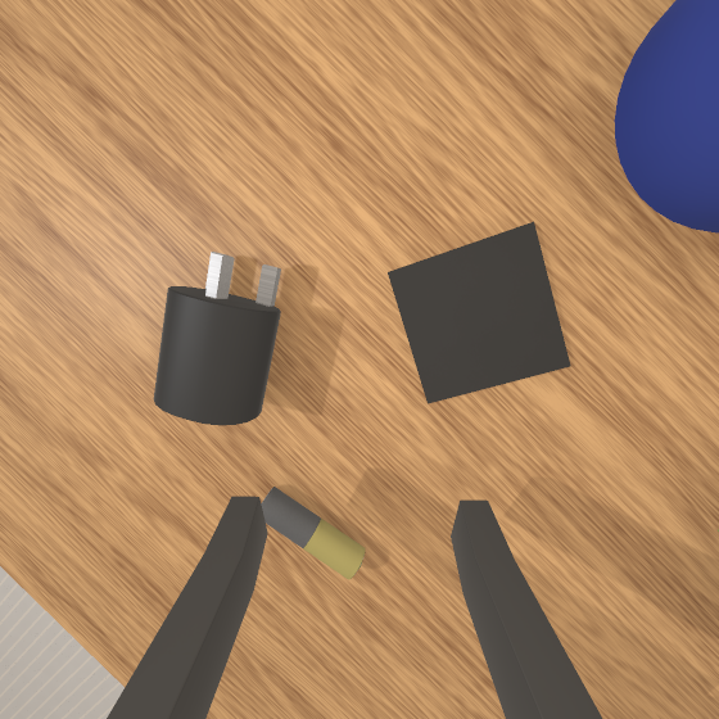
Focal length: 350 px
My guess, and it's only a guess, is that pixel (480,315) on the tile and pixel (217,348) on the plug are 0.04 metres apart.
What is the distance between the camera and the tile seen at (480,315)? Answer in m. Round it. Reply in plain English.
It's roughly 0.14 metres from the lens.
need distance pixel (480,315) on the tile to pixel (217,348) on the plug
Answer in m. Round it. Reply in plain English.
That's roughly 0.1 metres.
